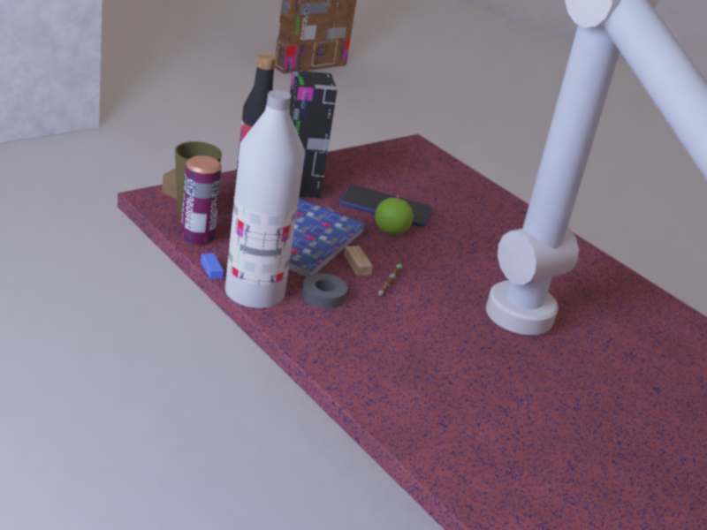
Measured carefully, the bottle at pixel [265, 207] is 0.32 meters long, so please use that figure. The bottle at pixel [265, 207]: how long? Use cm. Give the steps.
Actual size ~ 32.0 cm (your figure)
Answer: 32.0 cm
